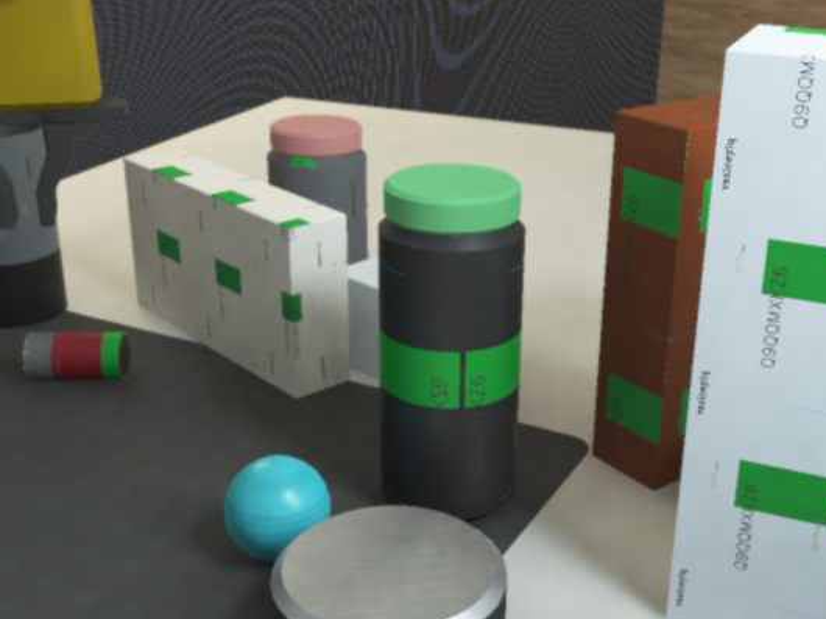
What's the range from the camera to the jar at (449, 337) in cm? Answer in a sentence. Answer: The distance from the camera to the jar at (449, 337) is 45.5 centimeters.
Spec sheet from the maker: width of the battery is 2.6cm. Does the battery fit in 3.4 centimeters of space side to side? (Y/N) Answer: Y.
